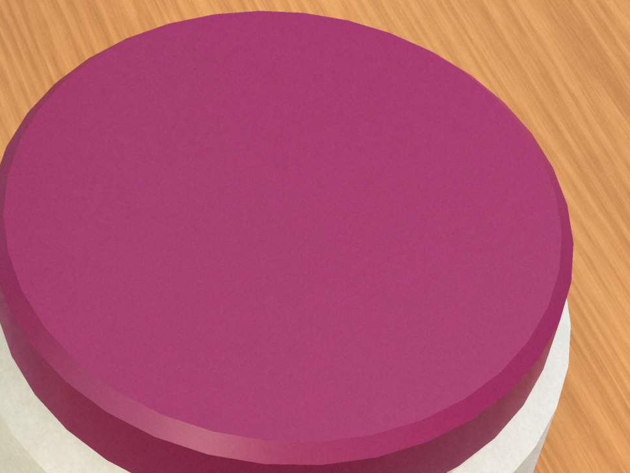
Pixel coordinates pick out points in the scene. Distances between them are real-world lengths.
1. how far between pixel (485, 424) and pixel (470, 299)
1.6 cm
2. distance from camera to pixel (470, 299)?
21.8 cm
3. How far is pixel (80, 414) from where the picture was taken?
21 cm
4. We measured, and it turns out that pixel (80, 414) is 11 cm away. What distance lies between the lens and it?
11 cm
